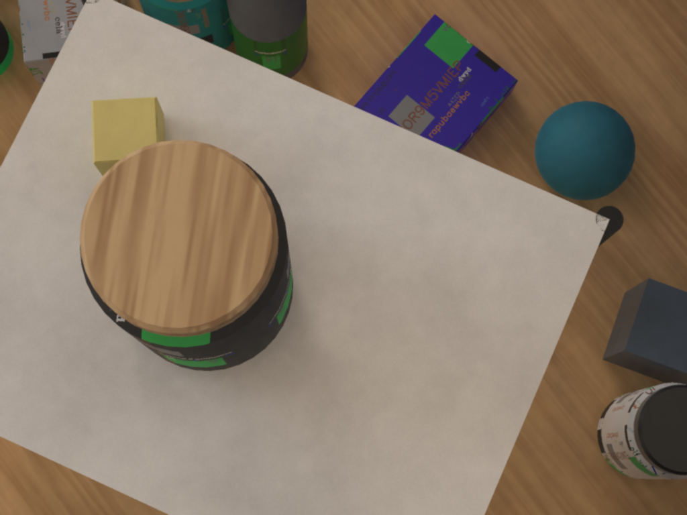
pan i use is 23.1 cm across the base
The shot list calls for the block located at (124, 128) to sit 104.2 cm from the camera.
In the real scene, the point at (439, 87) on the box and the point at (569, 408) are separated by 25.1 cm, point to point.
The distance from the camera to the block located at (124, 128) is 60.6 cm.
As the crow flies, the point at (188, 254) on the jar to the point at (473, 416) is 19.6 cm.
